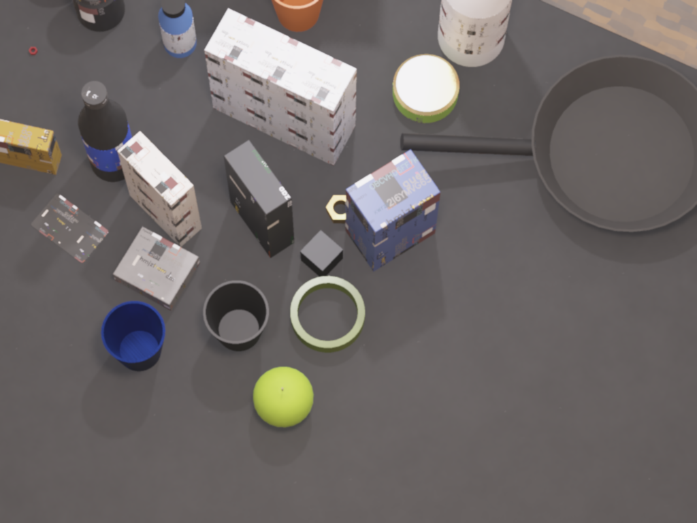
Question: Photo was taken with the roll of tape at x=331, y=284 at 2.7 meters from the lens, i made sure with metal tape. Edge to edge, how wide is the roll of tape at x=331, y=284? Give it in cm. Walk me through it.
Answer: Depth = 270.0 cm, as given
Edges: (290, 314), (364, 314)
Span in the image = 364 − 290 = 74 px
Focal length ≈ 2160 px
Actual span = depth × span in the image / focal length = 270.0 × 74 / 2160 = 9.2 cm
